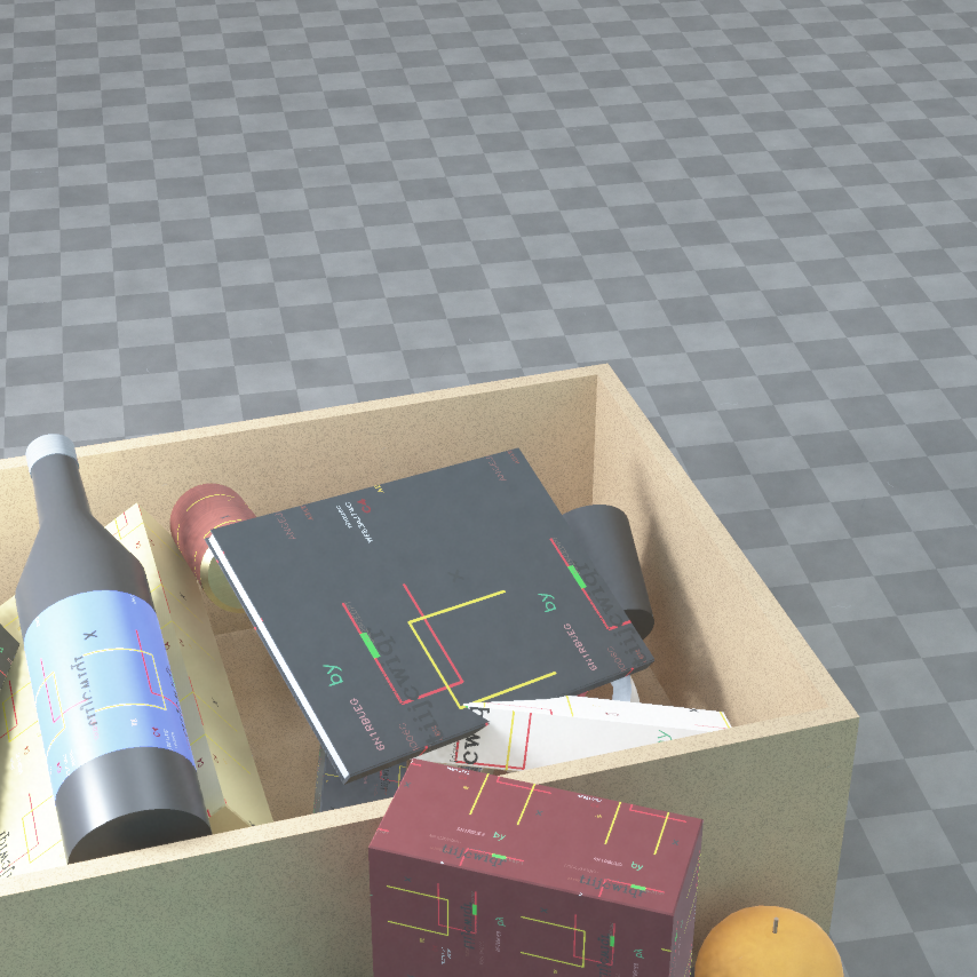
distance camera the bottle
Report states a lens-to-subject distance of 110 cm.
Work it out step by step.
Distance ≈ 110.0 cm (from the question)
There's nothing to calculate: the depth is 110.0 cm.
